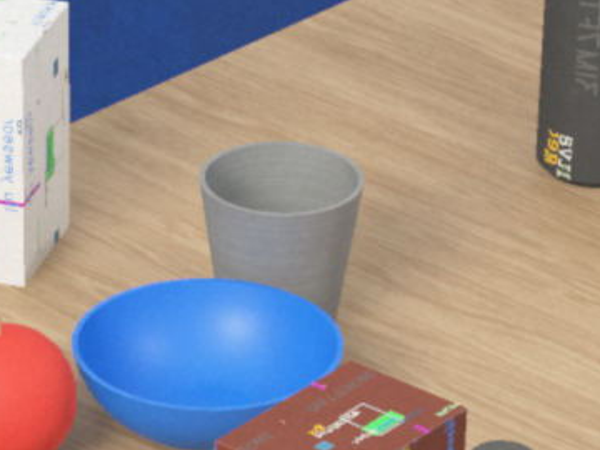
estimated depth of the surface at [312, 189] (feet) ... 7.2
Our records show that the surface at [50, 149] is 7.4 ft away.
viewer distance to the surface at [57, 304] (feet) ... 7.3
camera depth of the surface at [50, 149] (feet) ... 7.4
